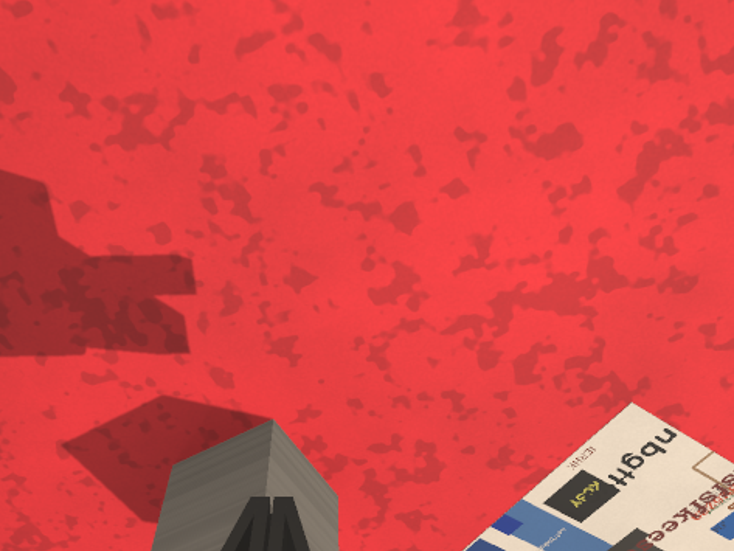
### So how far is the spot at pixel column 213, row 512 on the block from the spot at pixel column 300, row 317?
Around 50 millimeters, point to point.

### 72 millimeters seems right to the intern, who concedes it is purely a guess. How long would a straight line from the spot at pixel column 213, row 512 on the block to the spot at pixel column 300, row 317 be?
About 50 millimeters.

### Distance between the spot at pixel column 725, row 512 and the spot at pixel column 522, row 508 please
59 millimeters or so.

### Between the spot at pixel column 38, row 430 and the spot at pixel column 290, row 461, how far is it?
Close to 66 millimeters.

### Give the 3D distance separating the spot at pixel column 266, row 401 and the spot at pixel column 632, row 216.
It's about 98 millimeters.

